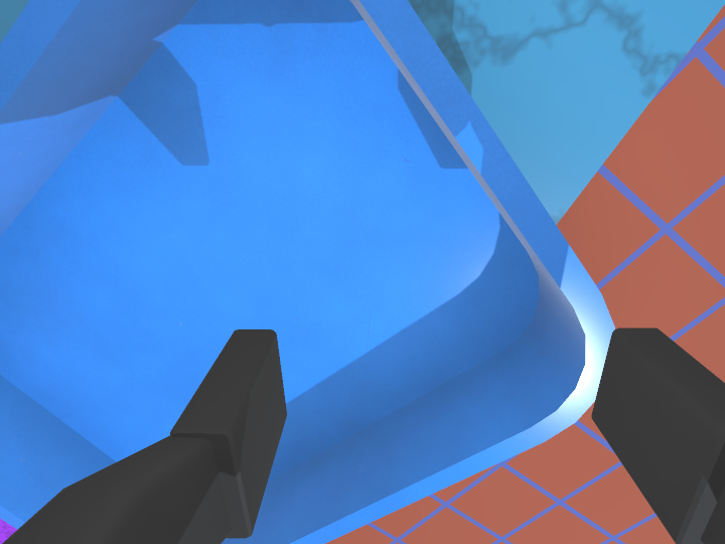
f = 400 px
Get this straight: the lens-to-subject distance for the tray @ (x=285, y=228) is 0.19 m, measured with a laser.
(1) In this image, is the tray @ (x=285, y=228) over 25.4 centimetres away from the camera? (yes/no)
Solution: No
